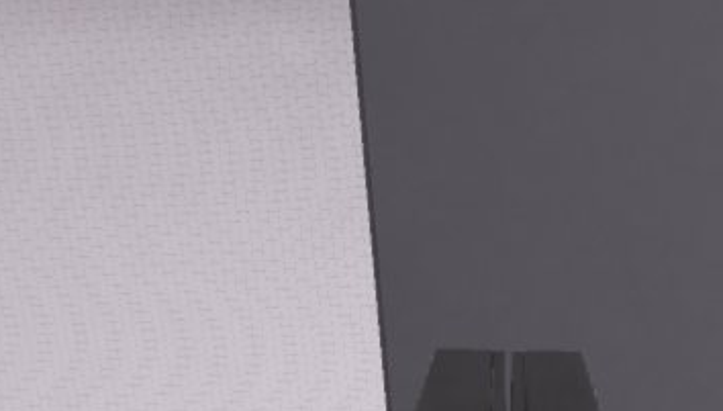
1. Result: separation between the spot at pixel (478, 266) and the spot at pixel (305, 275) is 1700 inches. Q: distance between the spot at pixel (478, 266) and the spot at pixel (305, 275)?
It looks closer to 34.9 inches, so I'd double-check that 1700 inches.
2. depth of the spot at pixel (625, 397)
10.2 inches
